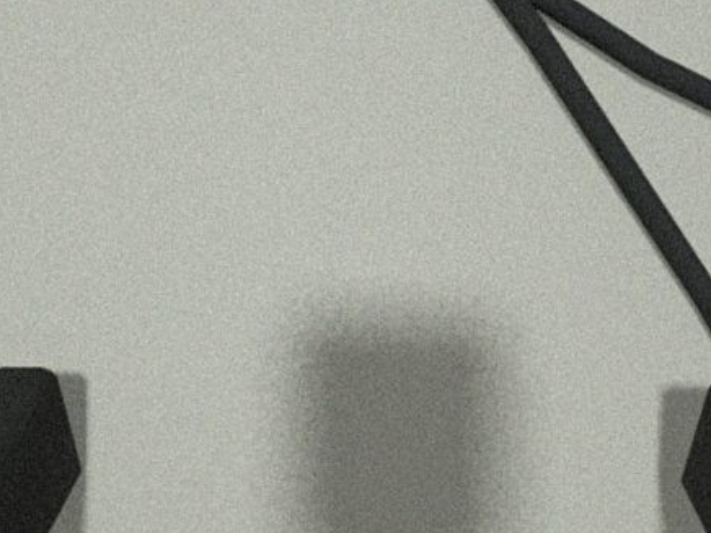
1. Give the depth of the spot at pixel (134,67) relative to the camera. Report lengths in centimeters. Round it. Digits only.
11
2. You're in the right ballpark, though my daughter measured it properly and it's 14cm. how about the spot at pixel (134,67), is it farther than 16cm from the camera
No
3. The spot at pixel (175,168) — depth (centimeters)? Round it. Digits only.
14
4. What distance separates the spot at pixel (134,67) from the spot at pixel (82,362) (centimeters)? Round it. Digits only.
6
